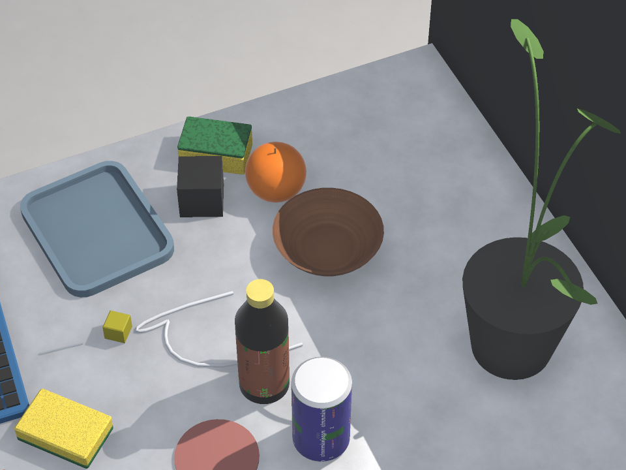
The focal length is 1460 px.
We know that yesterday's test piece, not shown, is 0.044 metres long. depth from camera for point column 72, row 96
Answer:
2.98 metres
